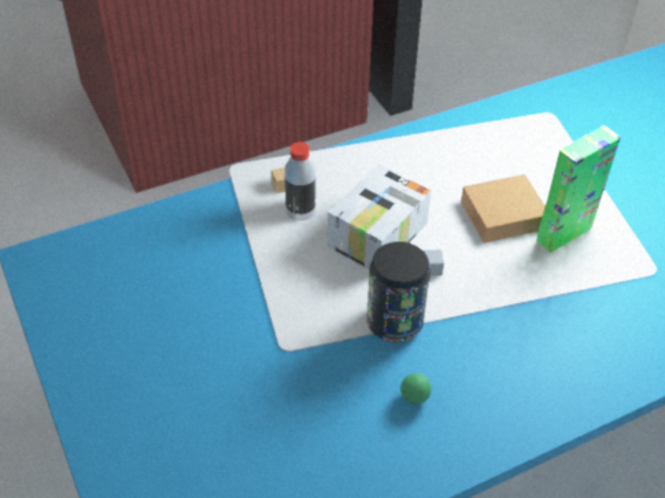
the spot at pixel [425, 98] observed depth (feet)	9.4
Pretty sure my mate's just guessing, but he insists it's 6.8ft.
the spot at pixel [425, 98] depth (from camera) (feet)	9.4
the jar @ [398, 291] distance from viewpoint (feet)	4.1
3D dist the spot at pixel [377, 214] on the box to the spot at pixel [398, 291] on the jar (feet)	0.6
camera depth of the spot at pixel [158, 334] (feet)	4.4
